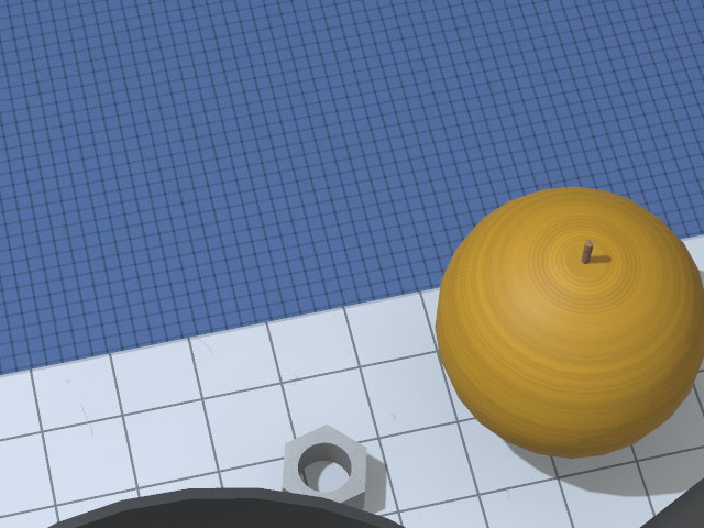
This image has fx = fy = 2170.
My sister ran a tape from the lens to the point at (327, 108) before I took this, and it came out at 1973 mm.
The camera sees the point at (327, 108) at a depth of 1973 mm.
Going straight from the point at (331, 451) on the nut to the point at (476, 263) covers 95 mm.
